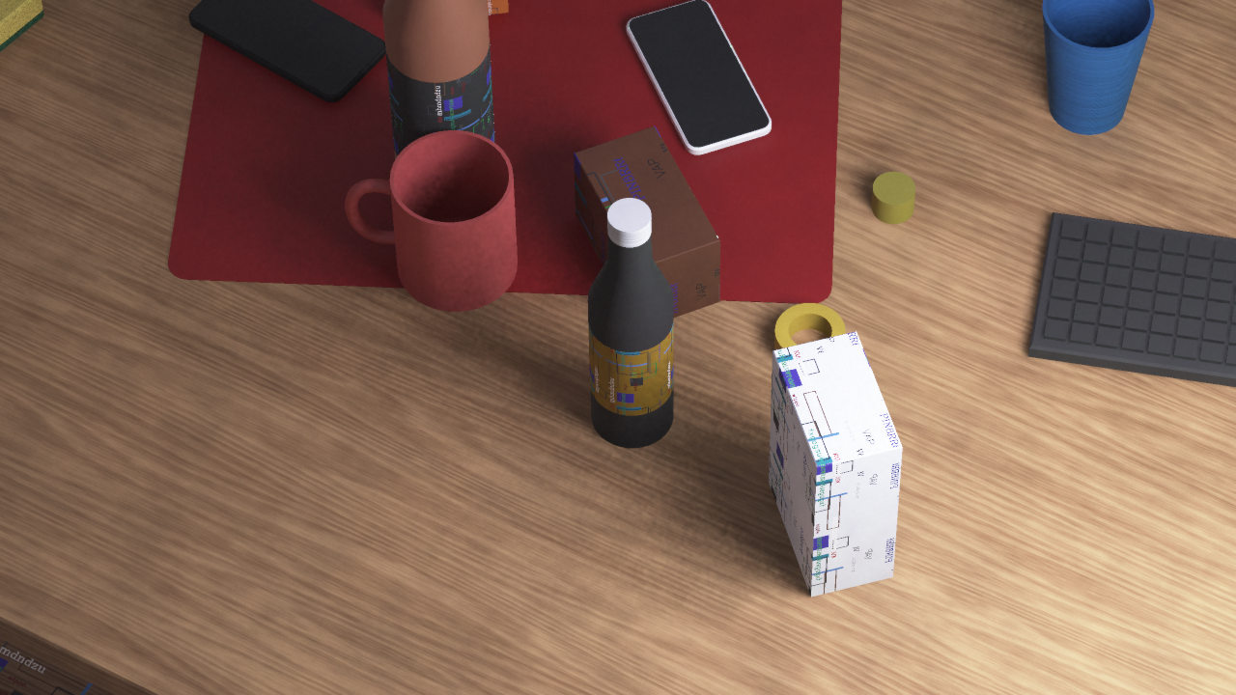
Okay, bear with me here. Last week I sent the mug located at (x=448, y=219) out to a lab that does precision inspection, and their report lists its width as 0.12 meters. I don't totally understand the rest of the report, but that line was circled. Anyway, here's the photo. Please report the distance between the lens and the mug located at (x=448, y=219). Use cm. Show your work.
True size = 12.0 cm (given)
Opposite edges: (397, 262), (513, 177)
Apparent size = sqrt((513 - 397)^2 + (262 - 177)^2) = 144 px
Focal length ≈ 4170 px
Distance = focal length * true size / apparent size = 4170 * 12.0 / 144 = 347.5 cm
